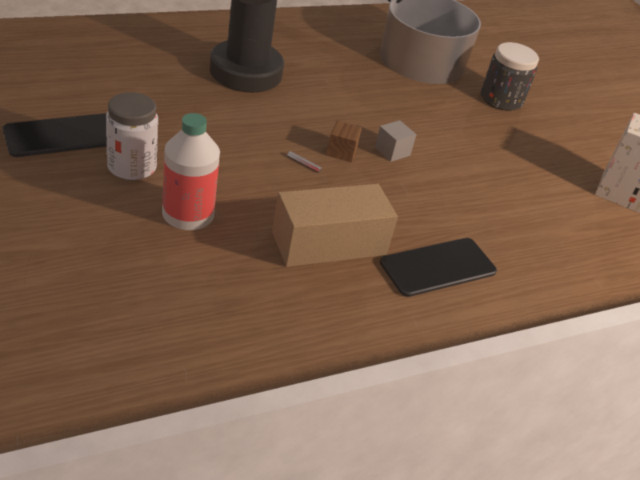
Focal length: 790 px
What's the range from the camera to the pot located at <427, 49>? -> 139.9cm
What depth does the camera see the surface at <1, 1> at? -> 285.6cm
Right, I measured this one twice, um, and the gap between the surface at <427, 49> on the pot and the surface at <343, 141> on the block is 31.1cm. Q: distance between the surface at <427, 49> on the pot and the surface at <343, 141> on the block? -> 31.1cm
